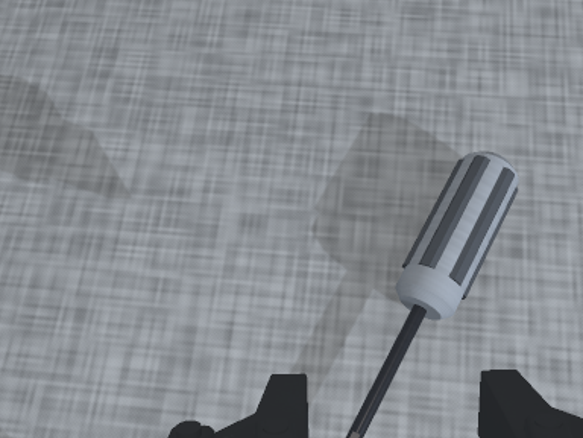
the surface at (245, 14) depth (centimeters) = 28
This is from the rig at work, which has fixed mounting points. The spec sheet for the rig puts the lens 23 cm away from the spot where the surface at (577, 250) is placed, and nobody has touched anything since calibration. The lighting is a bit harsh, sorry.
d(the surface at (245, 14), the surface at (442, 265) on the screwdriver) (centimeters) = 14
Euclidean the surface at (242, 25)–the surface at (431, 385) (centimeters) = 16
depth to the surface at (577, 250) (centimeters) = 23
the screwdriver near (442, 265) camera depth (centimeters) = 21
